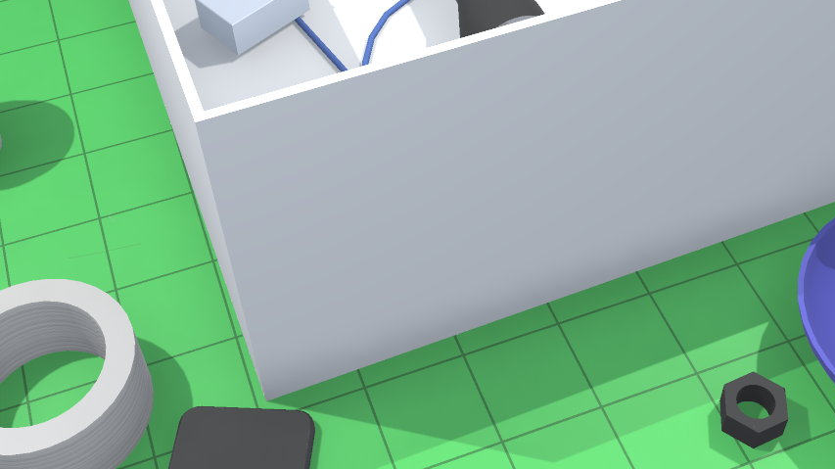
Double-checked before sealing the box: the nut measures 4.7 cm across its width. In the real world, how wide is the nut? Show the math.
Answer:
True size ≈ 4.7 cm (as stated)
There's nothing to calculate: the width is 4.7 cm.
